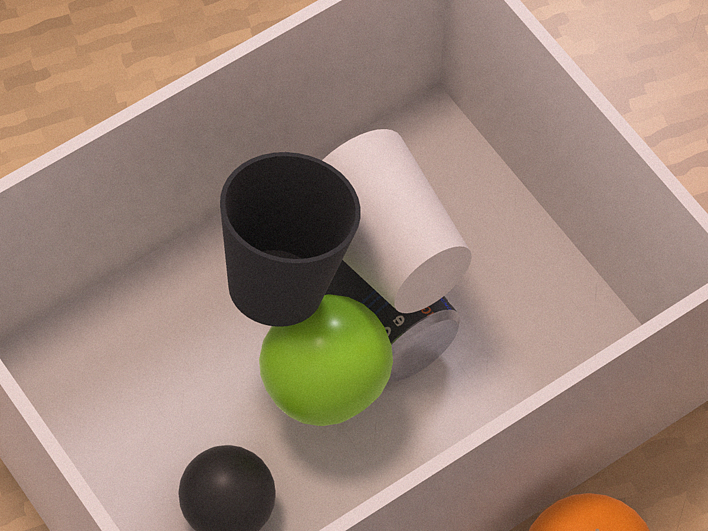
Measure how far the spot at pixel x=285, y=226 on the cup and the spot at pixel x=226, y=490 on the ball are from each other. 0.16 metres
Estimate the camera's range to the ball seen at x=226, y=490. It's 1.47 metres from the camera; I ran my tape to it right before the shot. 1.47 metres
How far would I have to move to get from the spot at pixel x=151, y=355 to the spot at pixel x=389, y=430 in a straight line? 0.16 metres
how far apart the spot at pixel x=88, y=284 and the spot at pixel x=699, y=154 0.42 metres
